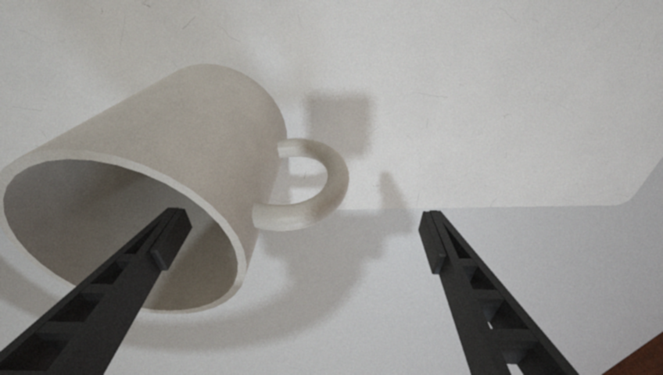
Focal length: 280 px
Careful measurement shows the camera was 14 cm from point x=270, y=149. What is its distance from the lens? 14 cm
